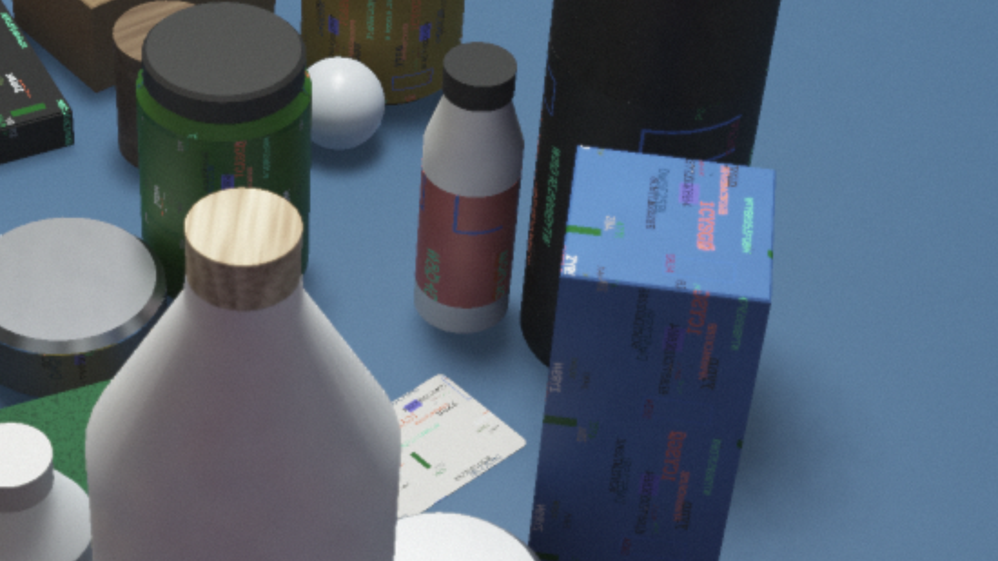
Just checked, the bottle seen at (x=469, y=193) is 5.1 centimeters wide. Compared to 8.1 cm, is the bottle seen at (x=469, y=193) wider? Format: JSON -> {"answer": false}
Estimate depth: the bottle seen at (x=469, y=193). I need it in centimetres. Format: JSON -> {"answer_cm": 121.8}
